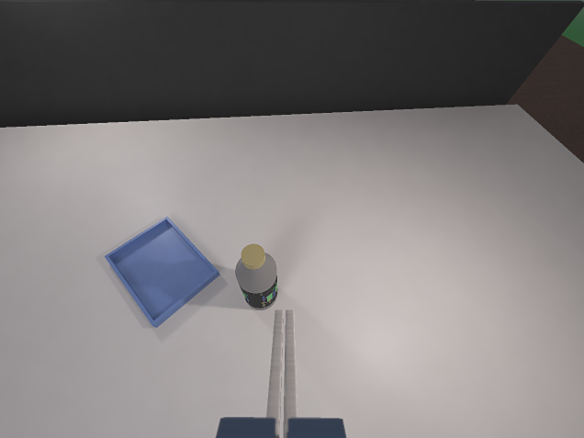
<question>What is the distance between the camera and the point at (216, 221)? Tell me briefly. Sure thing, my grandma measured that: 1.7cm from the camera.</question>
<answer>Roughly 52.6cm. The 1.7cm figure must have the wrong number or unit.</answer>
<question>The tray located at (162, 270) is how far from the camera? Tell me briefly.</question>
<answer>That's 45.8cm.</answer>
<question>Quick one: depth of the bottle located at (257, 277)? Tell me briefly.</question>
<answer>32.7cm.</answer>
